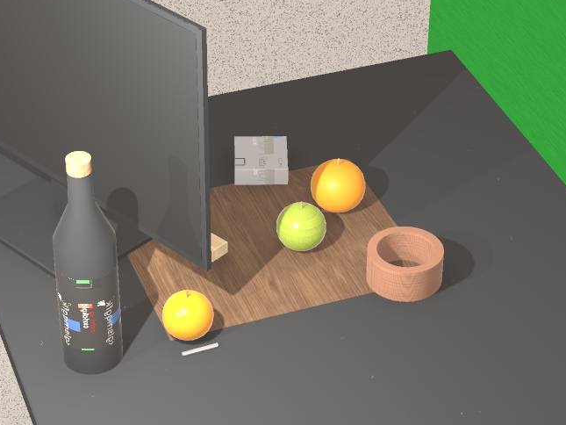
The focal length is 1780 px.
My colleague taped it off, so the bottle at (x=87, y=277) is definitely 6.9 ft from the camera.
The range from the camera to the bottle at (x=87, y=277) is 6.9 ft.
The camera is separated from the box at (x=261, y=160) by 8.3 ft.
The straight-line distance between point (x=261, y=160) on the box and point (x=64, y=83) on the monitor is 1.2 ft.
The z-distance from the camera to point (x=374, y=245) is 7.6 ft.
